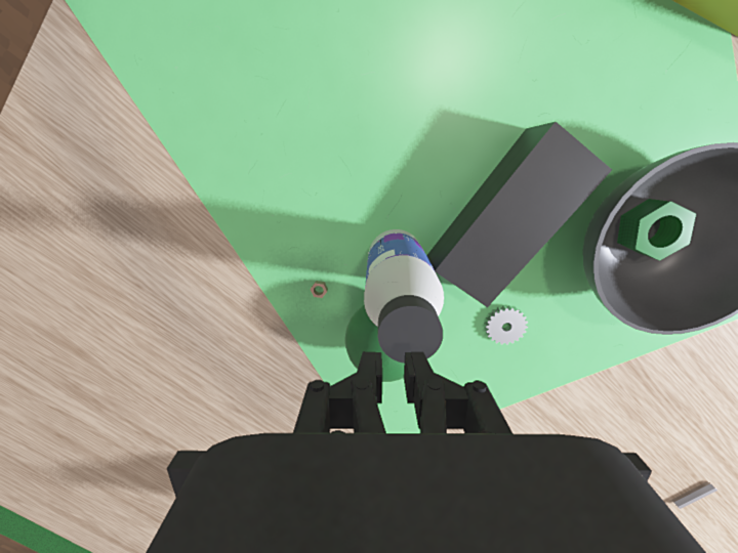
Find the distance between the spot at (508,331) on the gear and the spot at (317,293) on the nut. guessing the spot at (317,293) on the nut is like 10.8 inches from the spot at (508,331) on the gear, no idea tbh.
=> 6.9 inches
